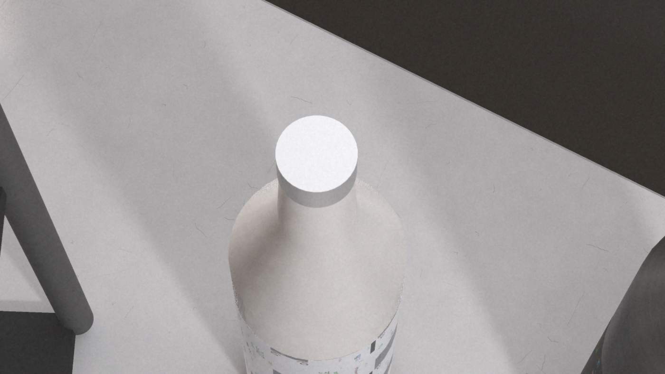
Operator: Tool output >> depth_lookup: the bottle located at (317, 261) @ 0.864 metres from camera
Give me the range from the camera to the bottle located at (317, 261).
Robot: 0.864 metres.
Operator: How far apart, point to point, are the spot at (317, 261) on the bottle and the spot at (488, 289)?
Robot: 0.316 metres.
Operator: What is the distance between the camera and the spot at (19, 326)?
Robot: 1.134 metres.
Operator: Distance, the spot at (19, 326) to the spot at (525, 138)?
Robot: 0.362 metres.
